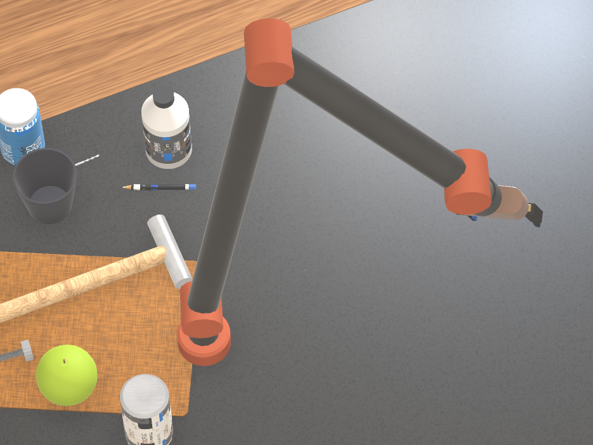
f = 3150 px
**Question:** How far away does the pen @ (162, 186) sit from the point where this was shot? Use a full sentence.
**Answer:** The pen @ (162, 186) sits 4.51 meters from the camera.

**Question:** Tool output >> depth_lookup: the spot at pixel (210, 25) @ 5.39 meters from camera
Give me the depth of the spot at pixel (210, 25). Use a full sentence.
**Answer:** The spot at pixel (210, 25) sits 5.39 meters from the camera.

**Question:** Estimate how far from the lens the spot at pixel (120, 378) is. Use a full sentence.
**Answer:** The distance between the lens and the spot at pixel (120, 378) is 4.37 meters.

